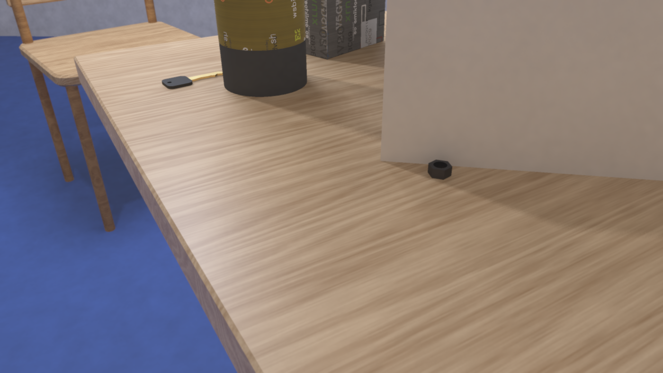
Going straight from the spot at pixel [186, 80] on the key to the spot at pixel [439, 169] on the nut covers 27cm.
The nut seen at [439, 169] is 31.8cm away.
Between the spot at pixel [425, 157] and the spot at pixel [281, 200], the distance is 10cm.
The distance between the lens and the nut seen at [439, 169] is 31.8cm.
